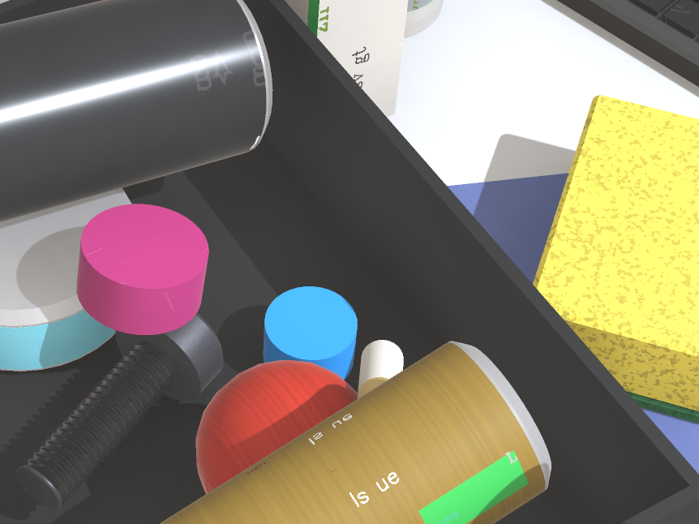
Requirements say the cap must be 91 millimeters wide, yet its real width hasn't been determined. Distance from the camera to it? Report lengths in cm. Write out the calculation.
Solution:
Actual size ≈ 4.3 cm
Edge pixels: (78, 260), (204, 278)
Size in the image = √((204 - 78)² + (278 - 260)²) = 127 px
Focal length ≈ 1820 px
Depth = focal length × actual size / size in the image = 1820 × 4.3 / 127 = 61.6 cm
